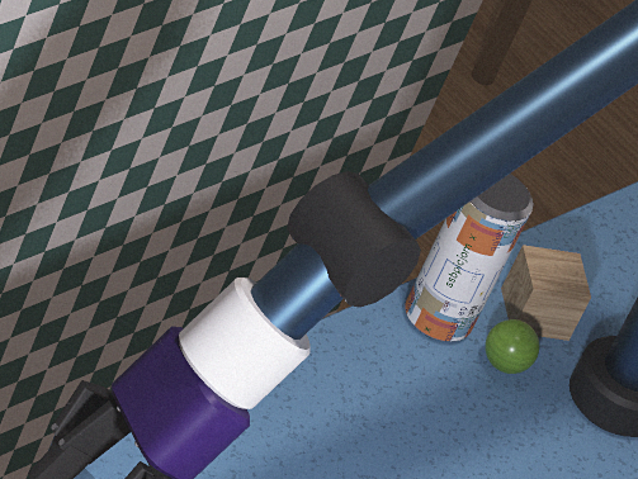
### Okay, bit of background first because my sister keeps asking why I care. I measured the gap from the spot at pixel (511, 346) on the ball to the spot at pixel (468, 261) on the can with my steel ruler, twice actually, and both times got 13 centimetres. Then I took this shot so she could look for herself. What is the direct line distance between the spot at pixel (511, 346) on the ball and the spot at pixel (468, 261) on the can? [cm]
According to the information above, 13 centimeters.

